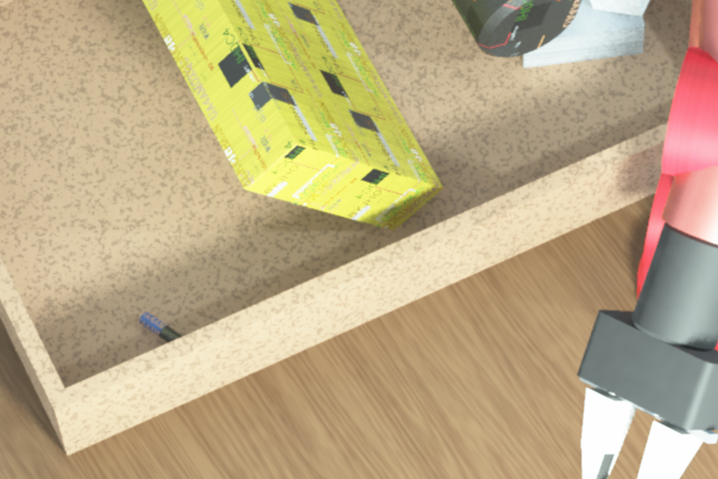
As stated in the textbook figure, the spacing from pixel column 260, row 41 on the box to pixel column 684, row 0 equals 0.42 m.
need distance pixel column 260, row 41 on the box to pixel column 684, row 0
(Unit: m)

0.42 m.

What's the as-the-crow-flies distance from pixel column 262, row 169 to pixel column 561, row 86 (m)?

0.37 m.

